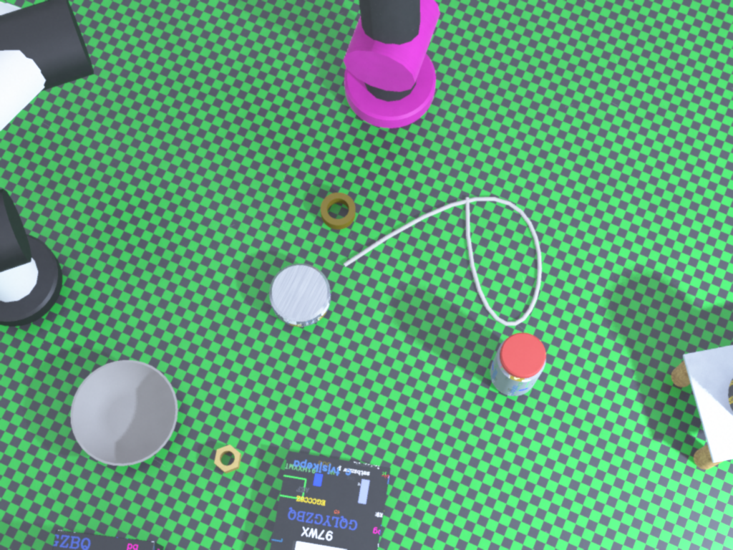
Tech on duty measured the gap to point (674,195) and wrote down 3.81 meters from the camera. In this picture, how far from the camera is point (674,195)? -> 3.81 meters.
